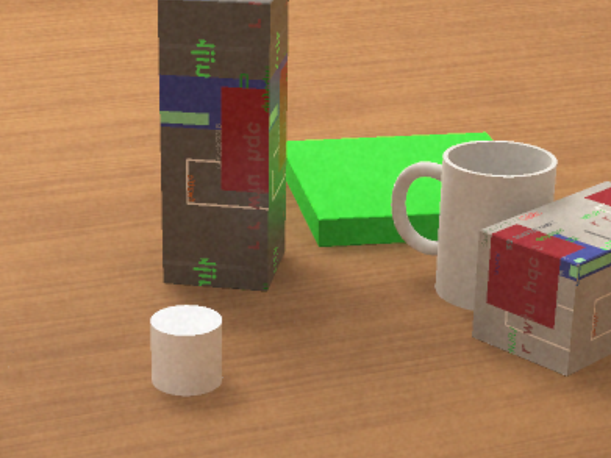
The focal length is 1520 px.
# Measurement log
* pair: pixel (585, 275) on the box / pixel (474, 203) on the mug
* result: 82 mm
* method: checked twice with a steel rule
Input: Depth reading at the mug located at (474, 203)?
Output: About 755 mm.
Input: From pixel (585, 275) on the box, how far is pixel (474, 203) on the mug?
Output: 82 mm.
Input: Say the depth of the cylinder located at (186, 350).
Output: About 674 mm.
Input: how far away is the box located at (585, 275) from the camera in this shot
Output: About 694 mm.
